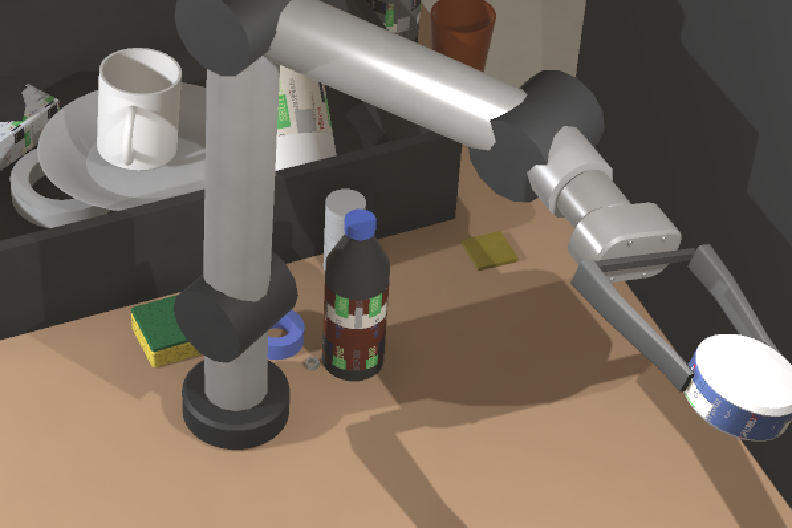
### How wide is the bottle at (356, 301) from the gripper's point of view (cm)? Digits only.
6

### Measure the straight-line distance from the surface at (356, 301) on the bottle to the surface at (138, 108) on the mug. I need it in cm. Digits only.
35

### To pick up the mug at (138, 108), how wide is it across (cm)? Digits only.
8

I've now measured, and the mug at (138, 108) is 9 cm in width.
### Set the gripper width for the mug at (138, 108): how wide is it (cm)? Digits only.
9

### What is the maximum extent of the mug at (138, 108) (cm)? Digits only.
14

